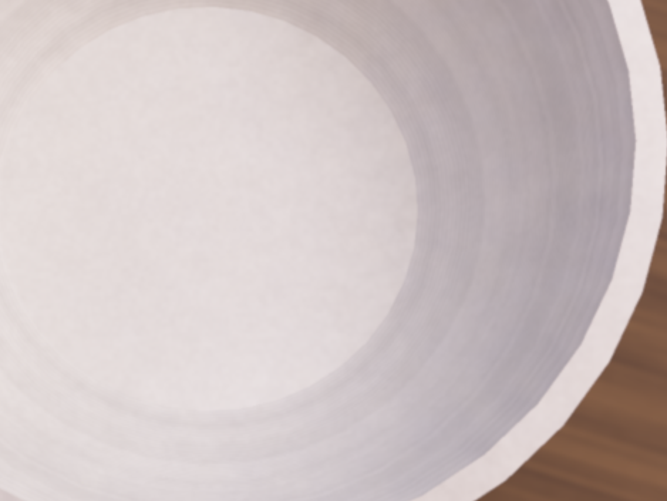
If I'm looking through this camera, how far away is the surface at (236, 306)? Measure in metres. 0.282 m
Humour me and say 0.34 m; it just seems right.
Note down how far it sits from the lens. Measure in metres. 0.282 m
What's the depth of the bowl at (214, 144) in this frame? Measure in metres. 0.287 m
